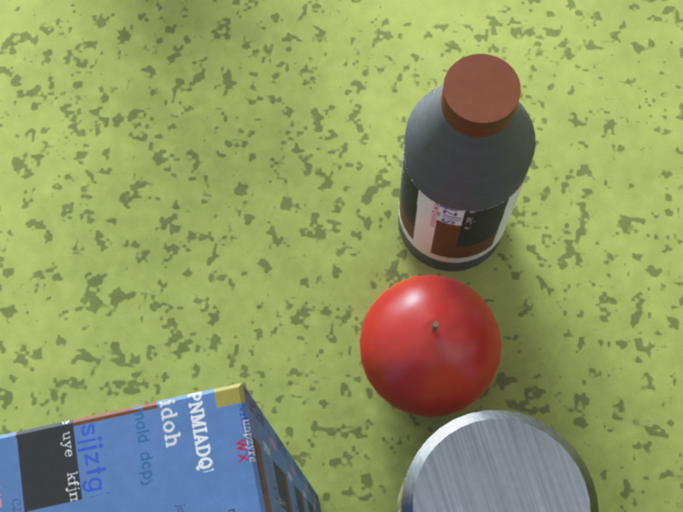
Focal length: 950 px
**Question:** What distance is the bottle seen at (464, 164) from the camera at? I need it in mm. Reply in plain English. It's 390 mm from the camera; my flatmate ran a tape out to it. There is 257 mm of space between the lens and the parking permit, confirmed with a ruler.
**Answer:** Based on your figure, 390 mm.

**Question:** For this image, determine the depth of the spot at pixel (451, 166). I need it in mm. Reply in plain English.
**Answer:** 393 mm.

